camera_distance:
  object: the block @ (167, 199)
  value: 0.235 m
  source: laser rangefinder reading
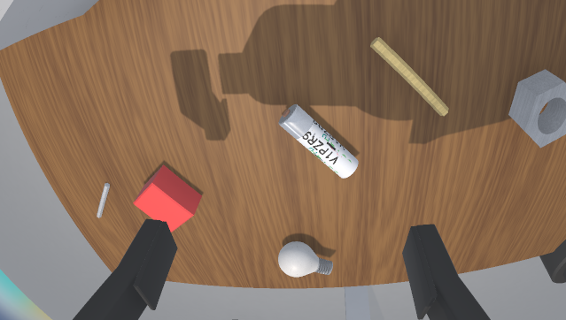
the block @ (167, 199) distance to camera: 0.235 m
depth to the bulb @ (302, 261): 0.262 m
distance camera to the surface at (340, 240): 0.282 m
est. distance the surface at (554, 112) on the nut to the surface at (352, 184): 0.177 m
